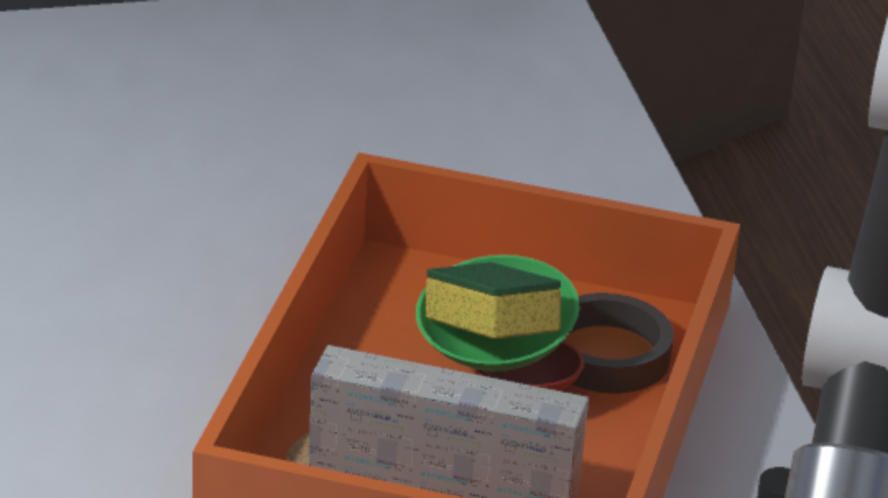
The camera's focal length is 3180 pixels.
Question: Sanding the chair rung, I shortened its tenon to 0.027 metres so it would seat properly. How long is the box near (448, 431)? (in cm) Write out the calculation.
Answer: Distance from the camera: about 218.0 cm
Endpoints: (312, 405), (581, 458)
Apparent span = sqrt((581 - 312)^2 + (458 - 405)^2) = 274 px
Physical span = distance from the camera * apparent span / focal length = 218.0 * 274 / 3180 = 18.8 cm
